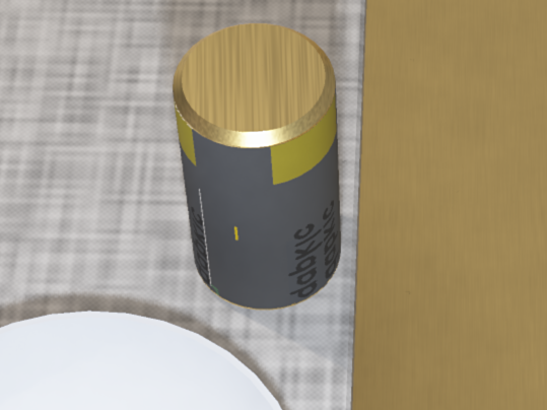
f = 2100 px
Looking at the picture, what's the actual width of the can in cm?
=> Close to 6.5 centimetres.
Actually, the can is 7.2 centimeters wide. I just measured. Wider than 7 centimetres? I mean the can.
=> yes
